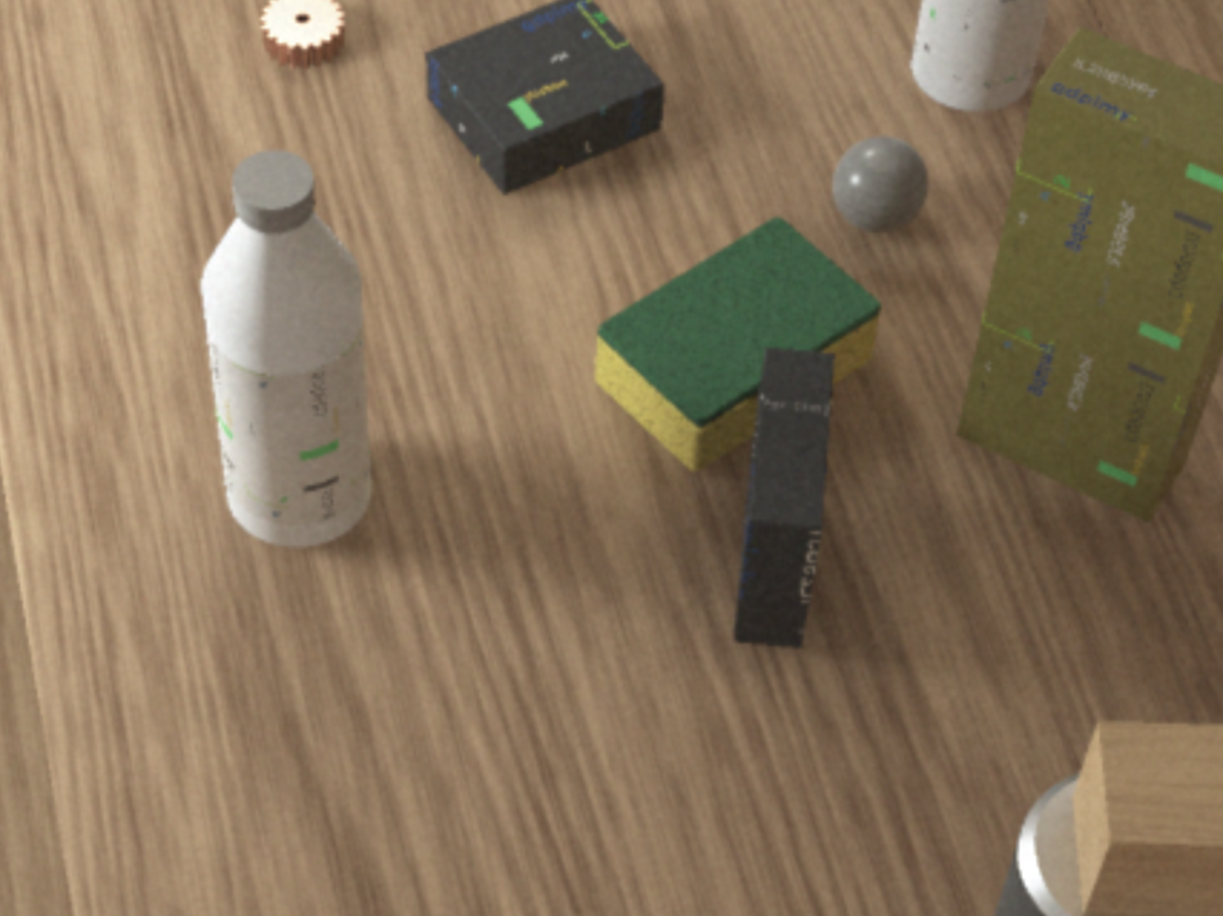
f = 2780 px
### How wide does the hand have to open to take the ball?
0.04 m

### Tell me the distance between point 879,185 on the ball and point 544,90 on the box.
0.16 m

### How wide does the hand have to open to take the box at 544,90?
0.09 m

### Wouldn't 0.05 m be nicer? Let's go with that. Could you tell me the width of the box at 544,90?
0.09 m

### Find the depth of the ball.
1.23 m

